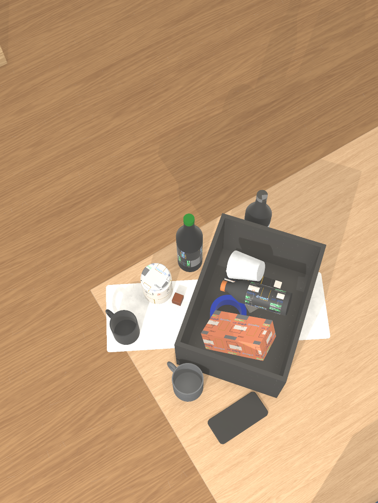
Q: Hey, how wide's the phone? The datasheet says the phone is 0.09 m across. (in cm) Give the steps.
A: Actual size = 9.0 cm (from the question)
There's nothing to calculate: the width is 9.0 cm.
